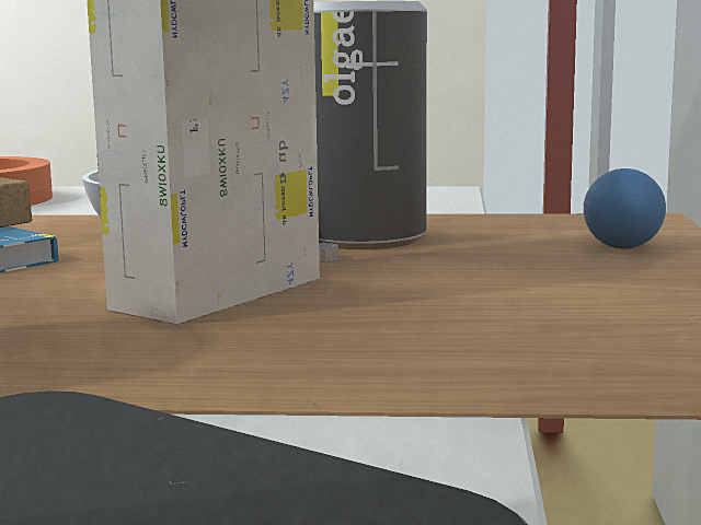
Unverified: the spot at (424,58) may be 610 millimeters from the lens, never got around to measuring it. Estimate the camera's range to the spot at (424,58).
533 millimeters

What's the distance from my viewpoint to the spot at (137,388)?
333 millimeters

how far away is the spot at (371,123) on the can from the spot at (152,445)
285 millimeters

